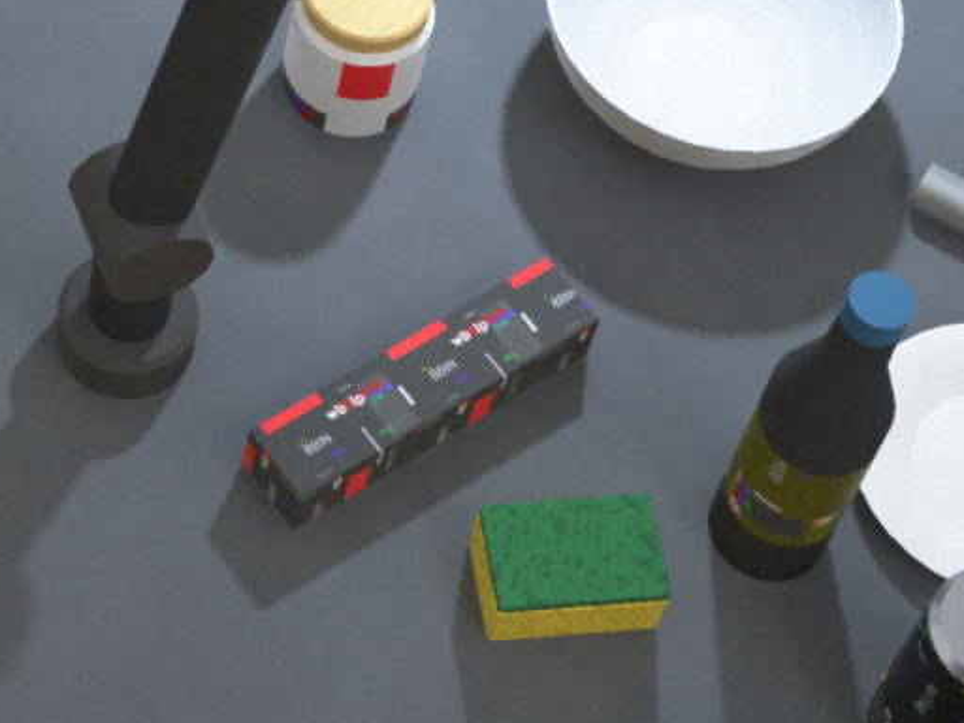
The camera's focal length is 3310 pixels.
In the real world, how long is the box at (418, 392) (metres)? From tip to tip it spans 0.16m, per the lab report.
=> You said it's 0.16m.
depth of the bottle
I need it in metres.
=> The camera is 1.26m from the bottle.
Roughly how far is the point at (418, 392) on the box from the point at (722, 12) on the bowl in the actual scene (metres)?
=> I get 0.27m.
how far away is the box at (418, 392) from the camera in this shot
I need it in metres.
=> That's 1.36m.
